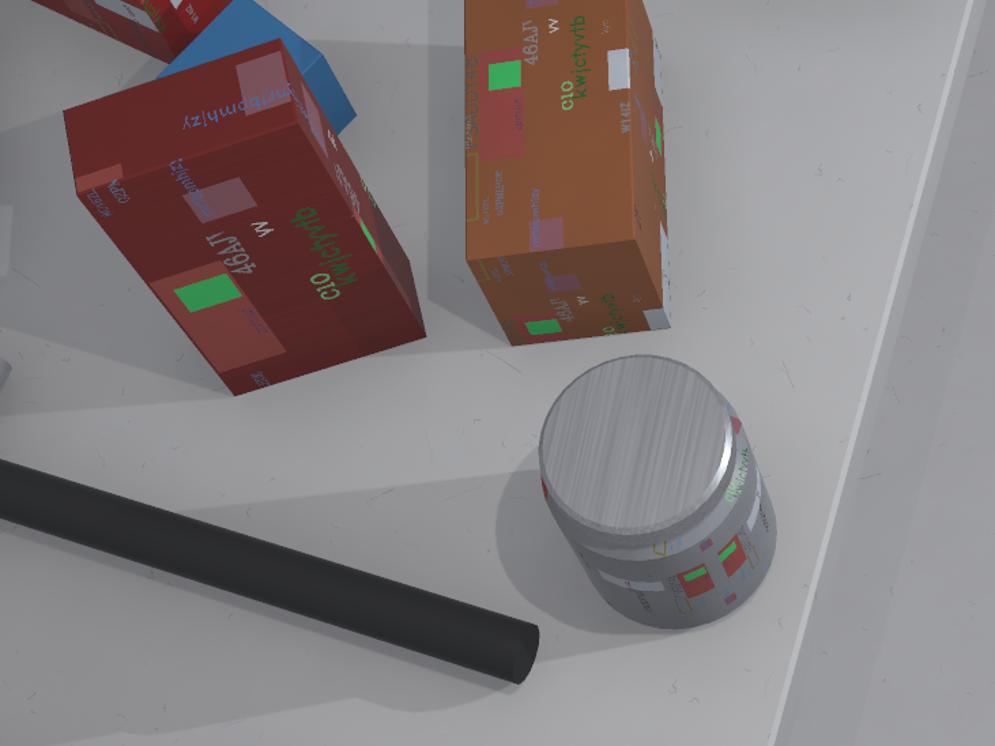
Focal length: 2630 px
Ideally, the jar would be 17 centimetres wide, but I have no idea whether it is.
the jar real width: 7 centimetres.
